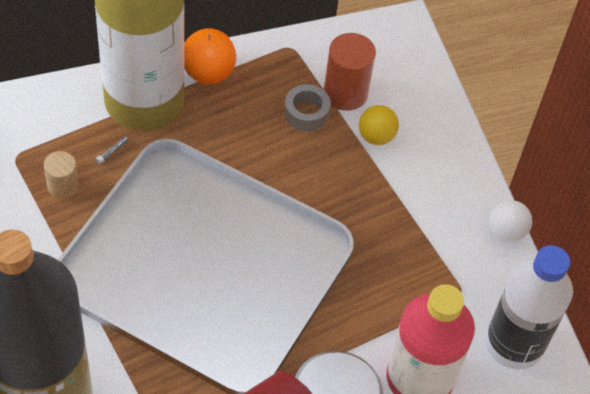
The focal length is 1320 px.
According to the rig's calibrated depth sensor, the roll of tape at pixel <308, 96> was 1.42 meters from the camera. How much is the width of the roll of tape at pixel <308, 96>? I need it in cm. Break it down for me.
Distance from the camera ≈ 142.0 cm (as stated)
Edges: (284, 104), (329, 111)
Apparent size = sqrt((329 - 284)^2 + (111 - 104)^2) = 46 px
Actual size = distance from the camera * apparent size / focal length = 142.0 * 46 / 1320 = 4.9 cm
